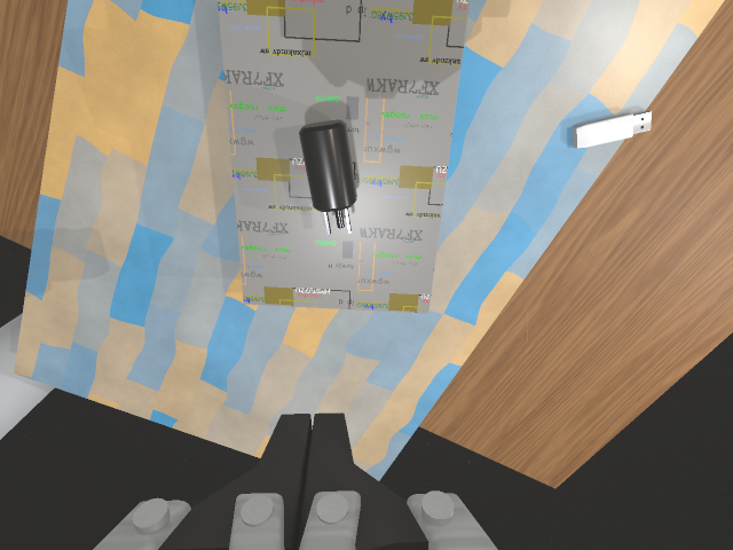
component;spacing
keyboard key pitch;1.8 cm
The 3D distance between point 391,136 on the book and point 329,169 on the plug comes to 5 cm.
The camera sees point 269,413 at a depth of 39.2 cm.
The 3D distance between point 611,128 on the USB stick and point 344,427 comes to 28.5 cm.
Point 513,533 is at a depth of 181.5 cm.
